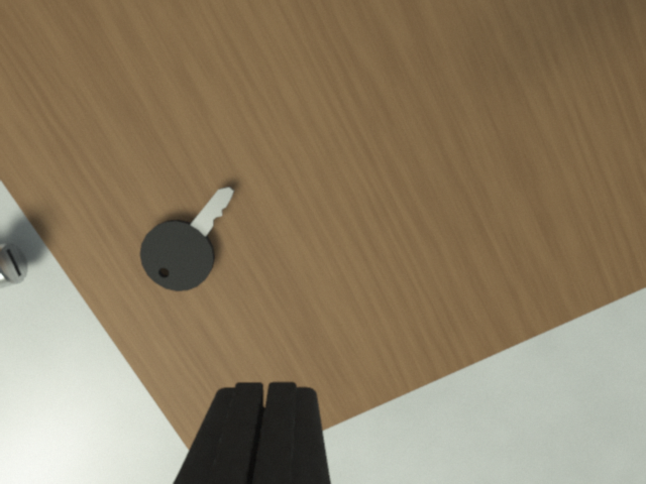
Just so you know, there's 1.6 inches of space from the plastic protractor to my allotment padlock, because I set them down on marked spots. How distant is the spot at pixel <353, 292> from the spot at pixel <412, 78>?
3.1 inches

